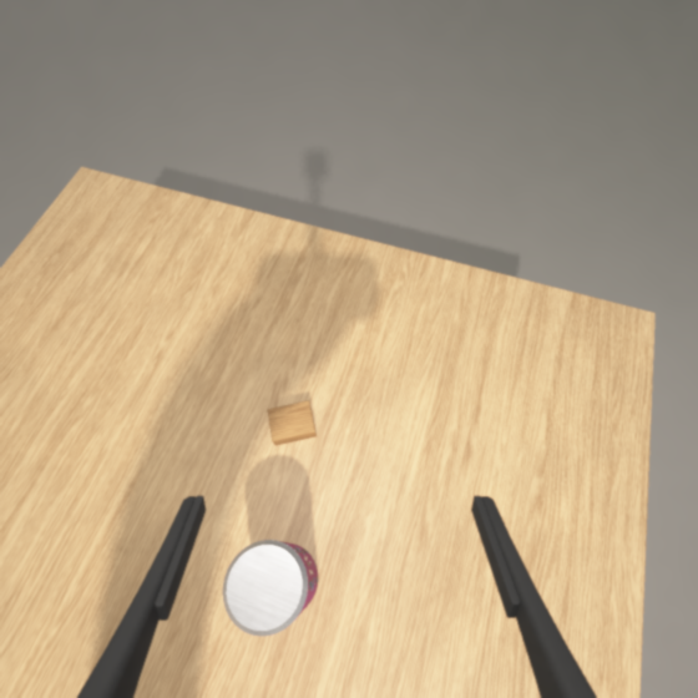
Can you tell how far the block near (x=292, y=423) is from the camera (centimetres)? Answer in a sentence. That's 49.2cm.
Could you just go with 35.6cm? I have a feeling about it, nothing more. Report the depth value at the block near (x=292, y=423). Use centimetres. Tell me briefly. Around 49.2cm.
